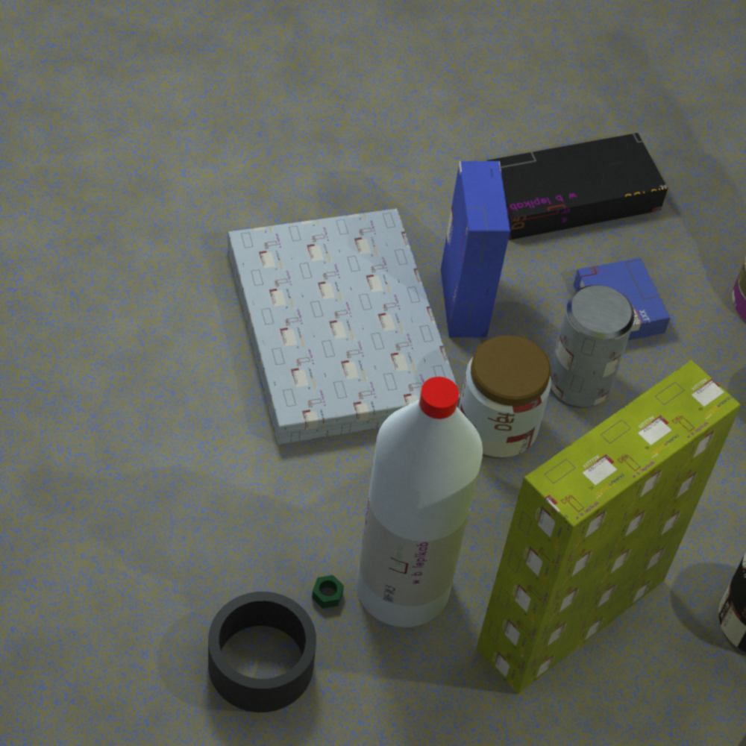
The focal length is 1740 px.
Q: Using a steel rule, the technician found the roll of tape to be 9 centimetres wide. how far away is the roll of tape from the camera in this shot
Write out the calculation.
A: Real size = 9.0 cm, as given
Endpoints: (208, 652), (315, 652)
Apparent size = 315 − 208 = 107 px
Distance from the camera = focal length × real size ÷ apparent size = 1740 × 9.0 ÷ 107 = 146.4 cm
